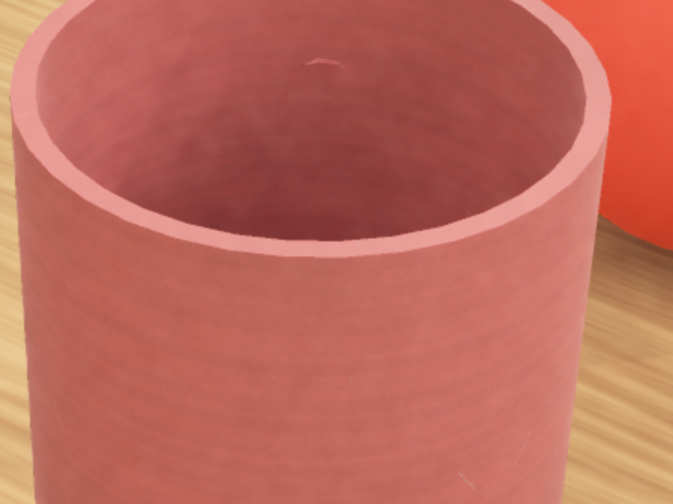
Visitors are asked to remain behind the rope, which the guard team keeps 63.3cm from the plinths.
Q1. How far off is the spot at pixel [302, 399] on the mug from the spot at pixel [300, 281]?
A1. 1.7cm

